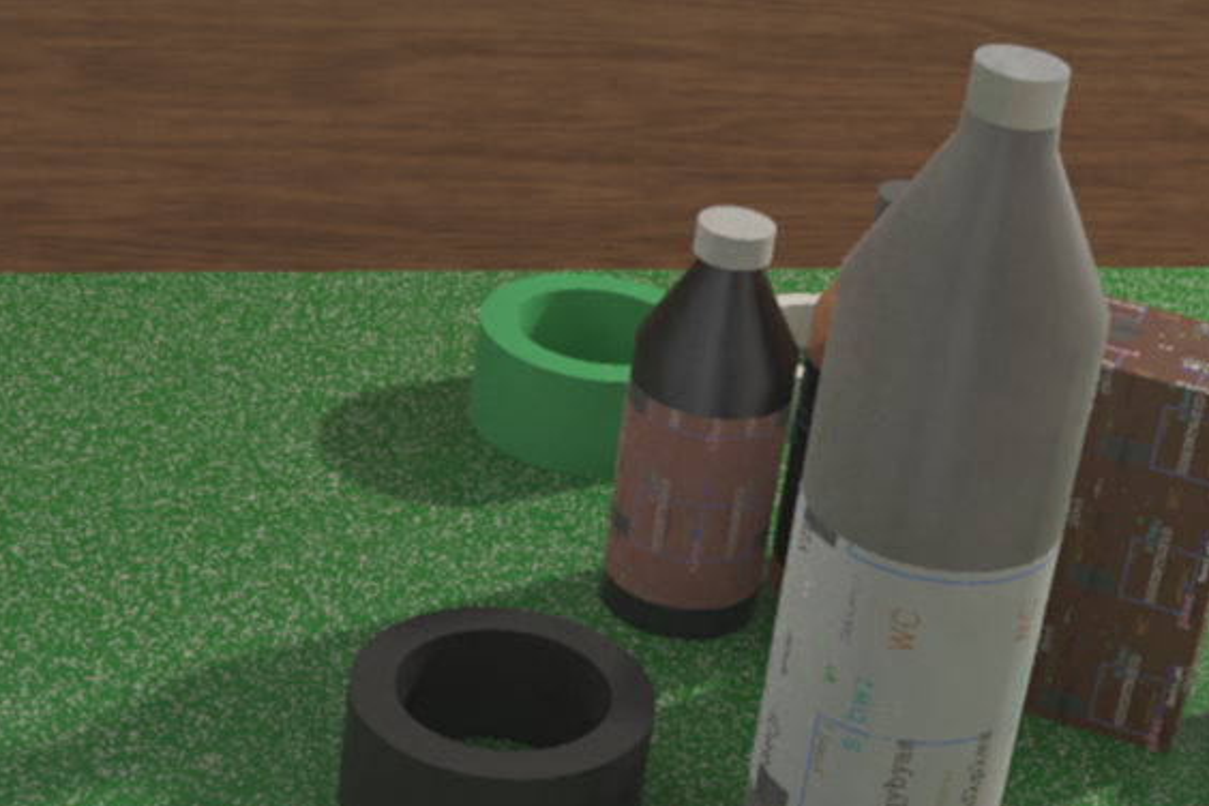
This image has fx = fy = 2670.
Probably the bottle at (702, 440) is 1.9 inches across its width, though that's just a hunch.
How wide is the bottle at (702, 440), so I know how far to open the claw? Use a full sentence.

Edge to edge, the bottle at (702, 440) spans 2.5 inches.

